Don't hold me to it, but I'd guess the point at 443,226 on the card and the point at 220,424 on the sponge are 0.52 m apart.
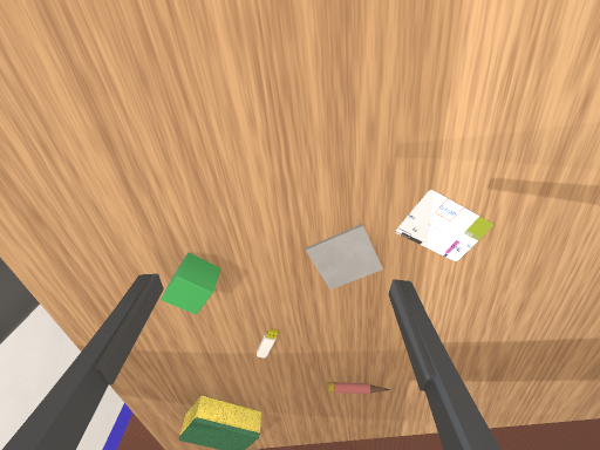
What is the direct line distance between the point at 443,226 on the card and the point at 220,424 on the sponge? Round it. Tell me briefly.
Straight line: 0.41 m.
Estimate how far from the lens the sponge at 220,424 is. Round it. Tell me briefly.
Depth: 0.42 m.
